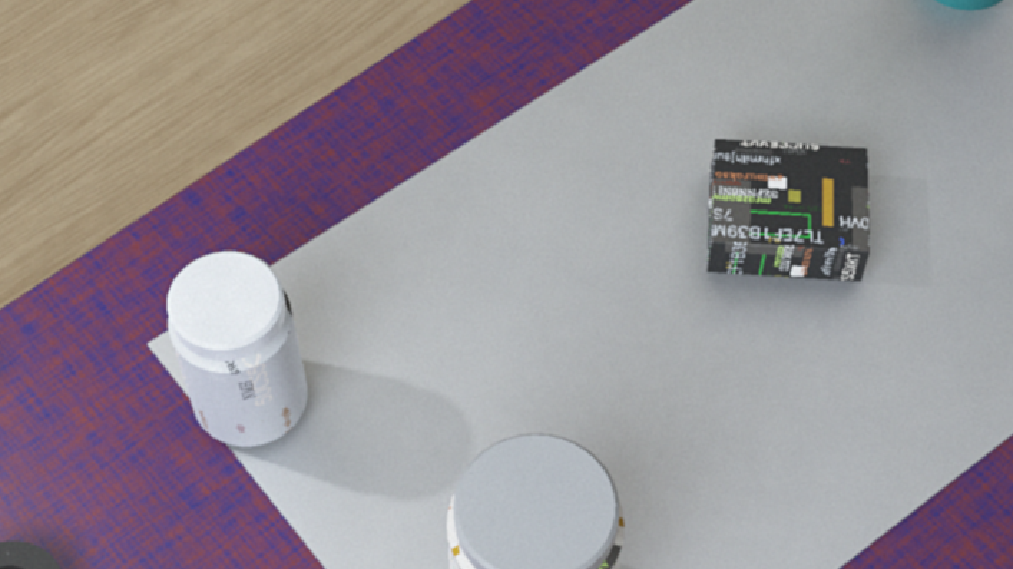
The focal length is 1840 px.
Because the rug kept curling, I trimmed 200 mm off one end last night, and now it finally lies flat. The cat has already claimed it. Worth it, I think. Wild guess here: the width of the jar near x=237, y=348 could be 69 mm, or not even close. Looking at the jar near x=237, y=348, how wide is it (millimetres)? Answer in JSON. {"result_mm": 60}
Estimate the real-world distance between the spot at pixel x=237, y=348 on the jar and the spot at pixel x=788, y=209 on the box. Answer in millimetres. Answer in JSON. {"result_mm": 326}
